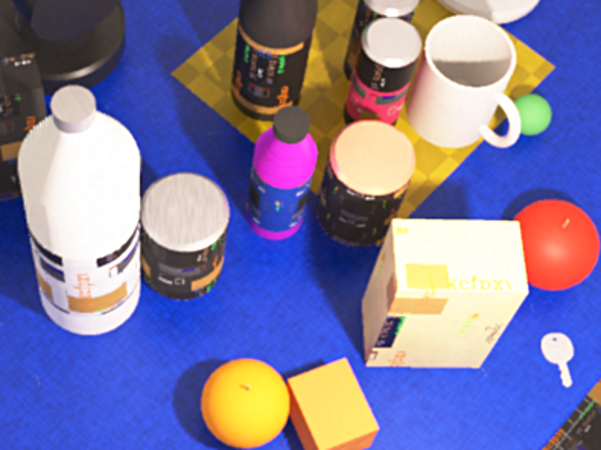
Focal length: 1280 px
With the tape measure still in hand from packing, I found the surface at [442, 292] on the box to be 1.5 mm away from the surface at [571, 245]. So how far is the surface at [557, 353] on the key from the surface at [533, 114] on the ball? Around 229 mm.
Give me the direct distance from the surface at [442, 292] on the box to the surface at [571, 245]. It looks closer to 187 mm, so I'd double-check that 1.5 mm.
